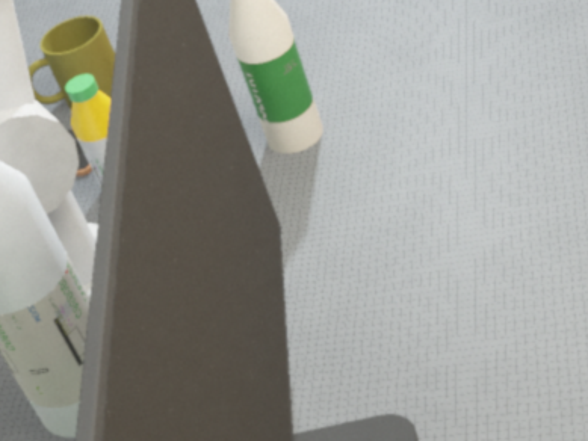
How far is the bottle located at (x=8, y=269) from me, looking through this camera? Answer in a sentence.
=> Measured from the camera, the bottle located at (x=8, y=269) is 39.7 inches away.
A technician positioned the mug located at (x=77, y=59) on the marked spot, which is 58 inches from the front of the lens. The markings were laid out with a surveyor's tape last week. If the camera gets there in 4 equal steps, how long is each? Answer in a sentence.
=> It works out to 14.5 inches.
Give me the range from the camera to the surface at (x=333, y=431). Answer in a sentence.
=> Along the camera's viewing axis, the surface at (x=333, y=431) is 41.1 inches out.
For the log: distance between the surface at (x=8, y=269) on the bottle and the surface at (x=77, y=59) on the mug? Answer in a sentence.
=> Between the surface at (x=8, y=269) on the bottle and the surface at (x=77, y=59) on the mug, the distance is 20.3 inches.
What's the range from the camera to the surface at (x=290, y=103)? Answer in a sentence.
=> The surface at (x=290, y=103) has a depth from the camera of 51.8 inches.
